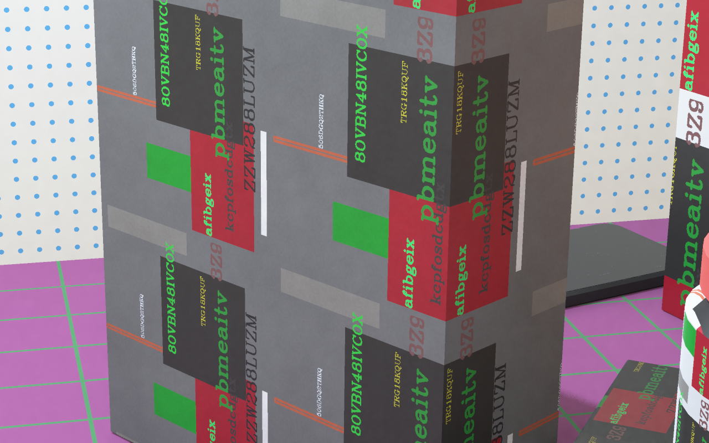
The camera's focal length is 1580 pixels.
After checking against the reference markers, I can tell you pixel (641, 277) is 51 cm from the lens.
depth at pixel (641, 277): 51 cm
